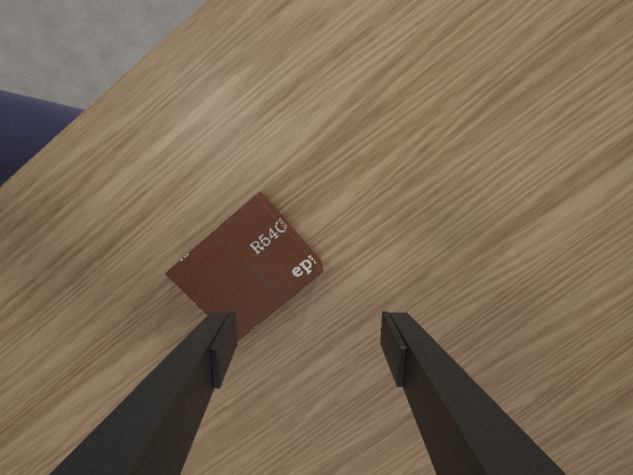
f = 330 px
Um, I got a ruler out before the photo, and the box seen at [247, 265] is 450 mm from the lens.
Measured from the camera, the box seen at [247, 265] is 450 mm away.
